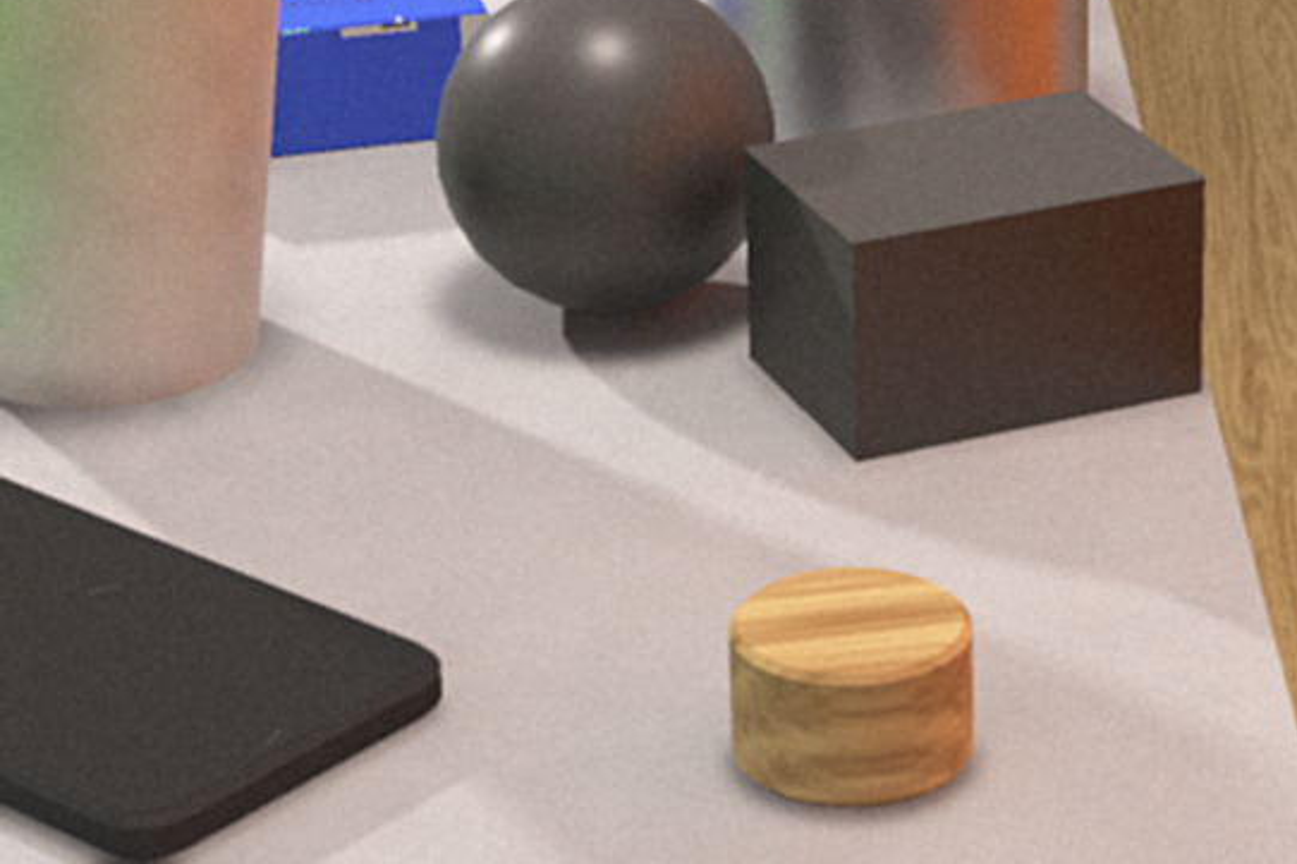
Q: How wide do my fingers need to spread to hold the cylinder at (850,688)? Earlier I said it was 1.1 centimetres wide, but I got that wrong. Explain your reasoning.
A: Depth ≈ 68.2 cm
Edges: (731, 688), (972, 688)
Size in pixels = 972 - 731 = 241 px
Focal length ≈ 4350 px
Real size = depth · size in pixels / focal length = 68.2 · 241 / 4350 = 3.8 cm
